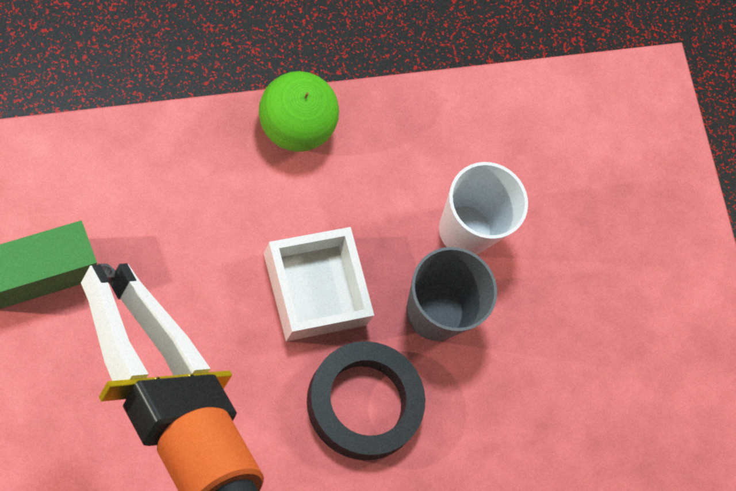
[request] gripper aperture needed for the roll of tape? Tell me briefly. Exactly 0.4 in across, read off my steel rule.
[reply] That 0.4 in doesn't fit this picture. I'd estimate 0.4 feet.
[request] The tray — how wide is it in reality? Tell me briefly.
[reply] 0.3 feet, roughly.
